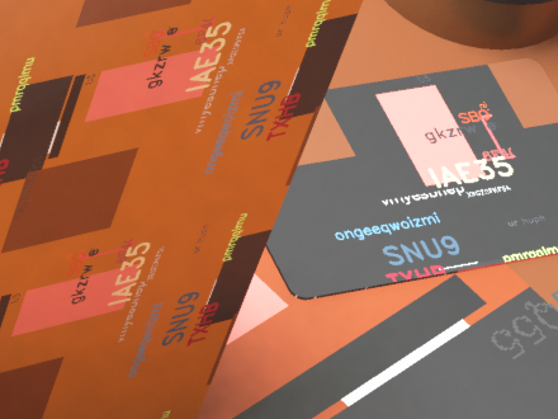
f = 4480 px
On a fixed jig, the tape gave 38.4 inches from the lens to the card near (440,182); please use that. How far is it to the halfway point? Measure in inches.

19.2 inches

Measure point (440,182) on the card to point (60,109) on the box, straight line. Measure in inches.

7.4 inches

